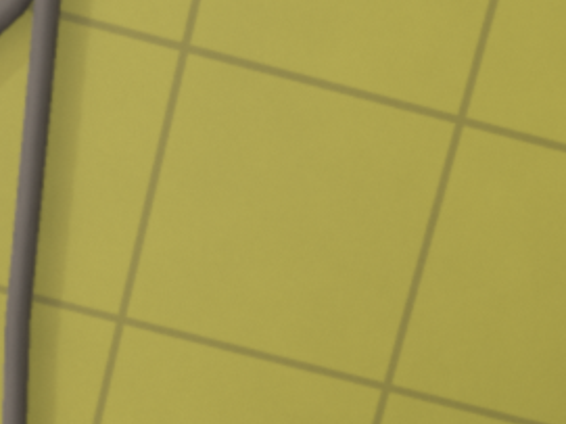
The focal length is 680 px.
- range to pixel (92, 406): 0.091 metres
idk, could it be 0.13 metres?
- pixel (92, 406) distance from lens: 0.091 metres
